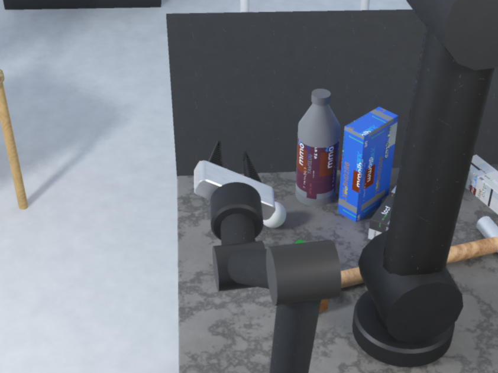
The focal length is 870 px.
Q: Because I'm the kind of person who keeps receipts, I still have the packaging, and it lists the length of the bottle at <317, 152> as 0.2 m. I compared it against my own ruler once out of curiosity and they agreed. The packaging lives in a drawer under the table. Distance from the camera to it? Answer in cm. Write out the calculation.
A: Physical size ≈ 20.0 cm (given)
Edges: (315, 206), (321, 88)
Size in pixels = √((321 − 315)² + (206 − 88)²) = 118 px
Depth = focal length × physical size / size in pixels = 870 × 20.0 / 118 = 147.5 cm
